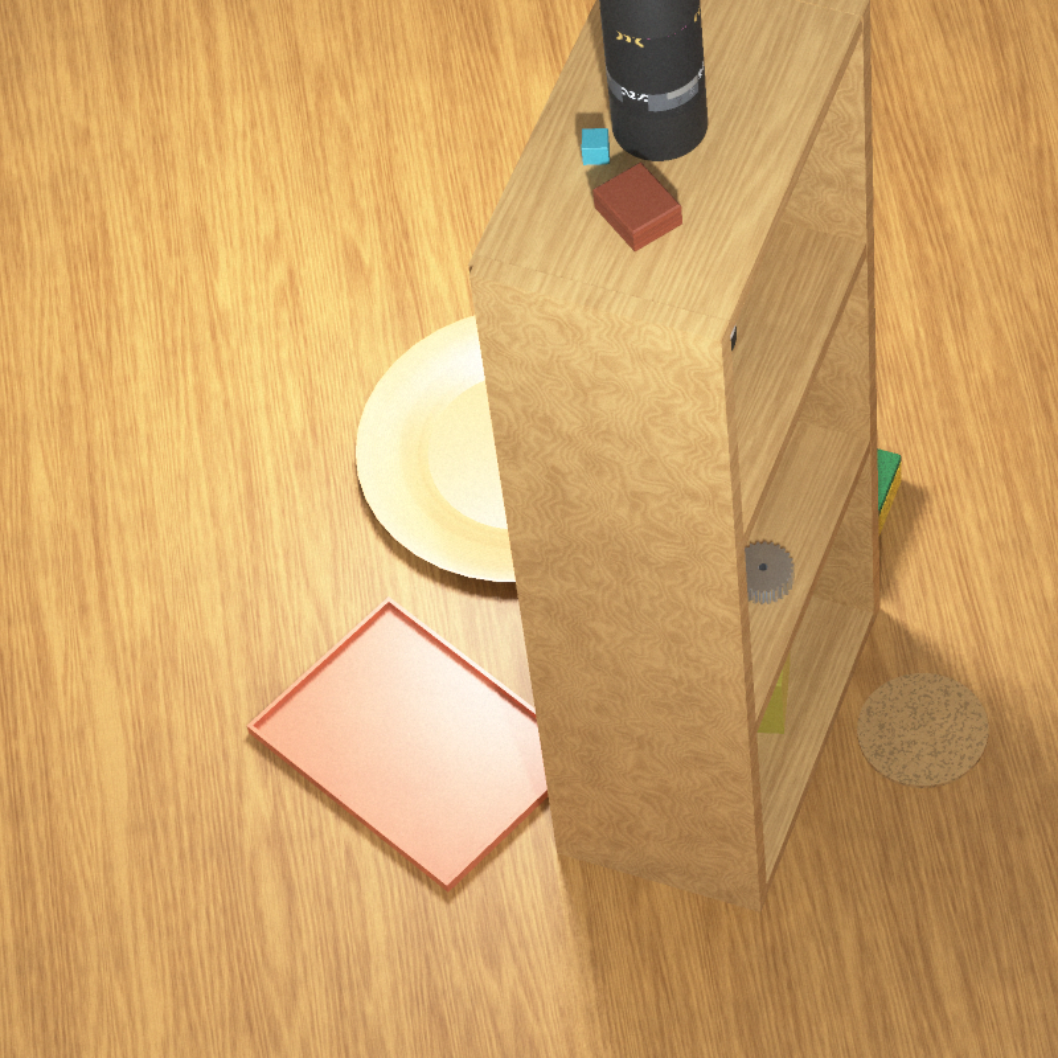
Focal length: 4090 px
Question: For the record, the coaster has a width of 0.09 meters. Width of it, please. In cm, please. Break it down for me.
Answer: Actual size: about 9.0 cm (your figure)
No estimate is needed, so the answer is 9.0 cm.
